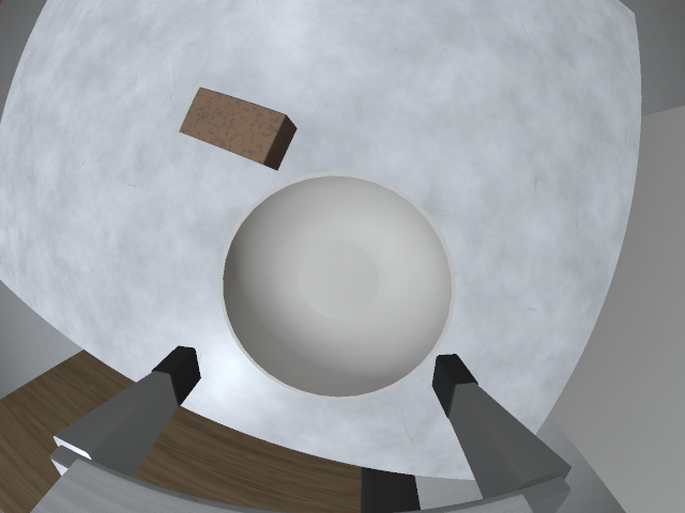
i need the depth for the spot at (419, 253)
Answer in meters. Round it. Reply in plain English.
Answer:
Looks like 0.21 m.
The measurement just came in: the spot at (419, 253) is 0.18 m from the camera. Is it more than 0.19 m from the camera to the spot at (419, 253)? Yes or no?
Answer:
no
